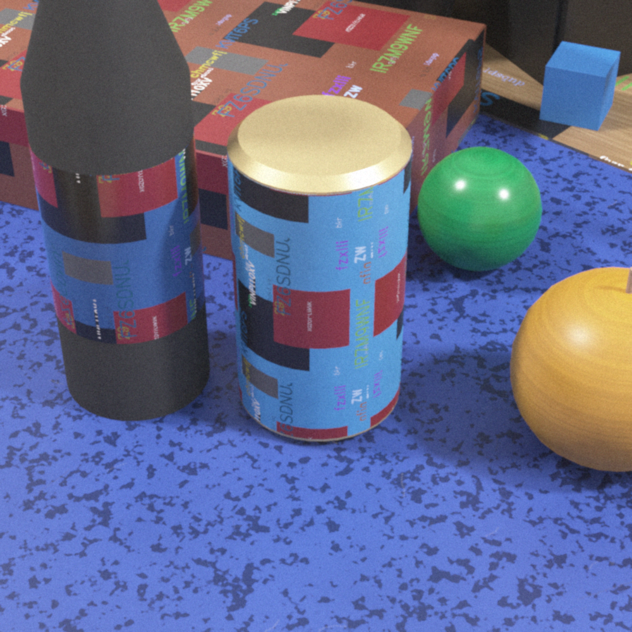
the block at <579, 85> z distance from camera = 68.5 centimetres
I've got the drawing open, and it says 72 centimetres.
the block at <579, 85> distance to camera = 72 centimetres
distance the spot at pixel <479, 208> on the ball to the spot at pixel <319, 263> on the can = 14.1 centimetres
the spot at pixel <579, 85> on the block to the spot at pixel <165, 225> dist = 32.5 centimetres
